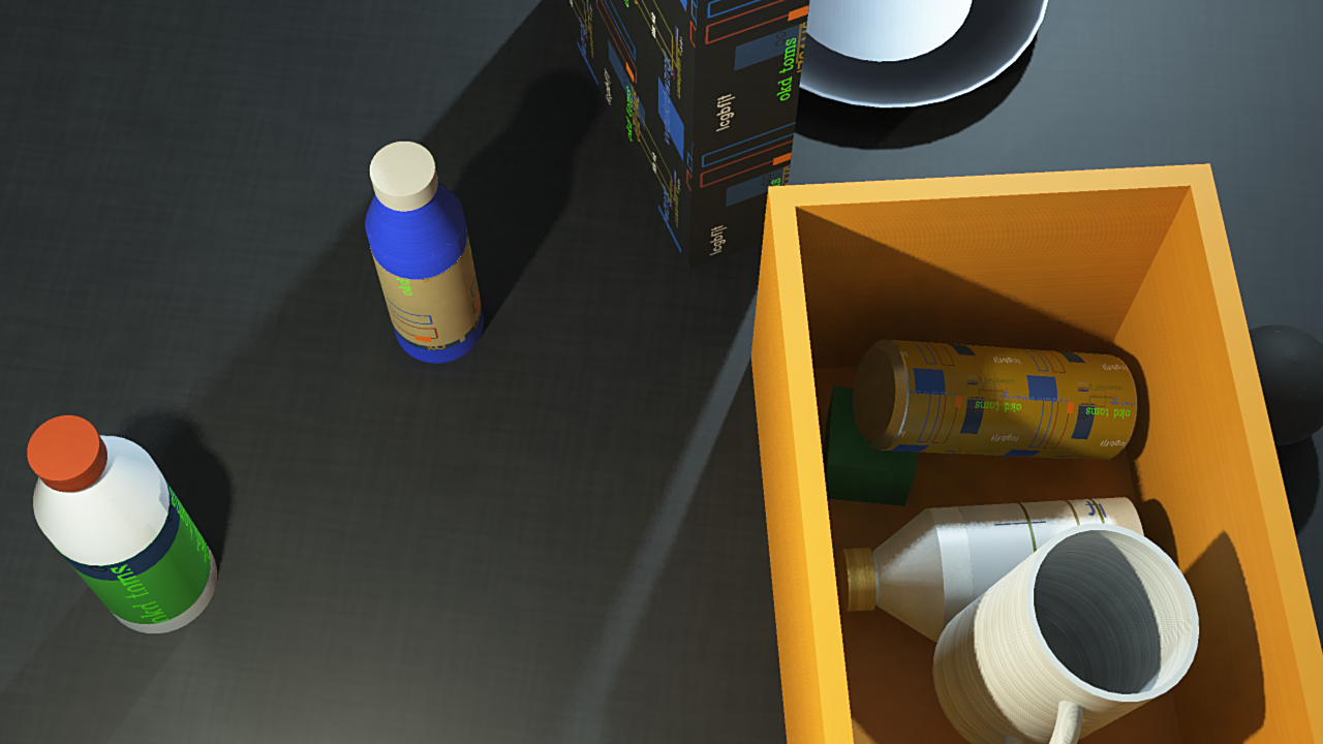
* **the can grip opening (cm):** 5.2
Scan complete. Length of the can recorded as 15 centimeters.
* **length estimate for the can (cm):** 15
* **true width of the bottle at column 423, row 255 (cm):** 4.9
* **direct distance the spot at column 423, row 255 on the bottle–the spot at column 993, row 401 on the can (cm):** 29.9
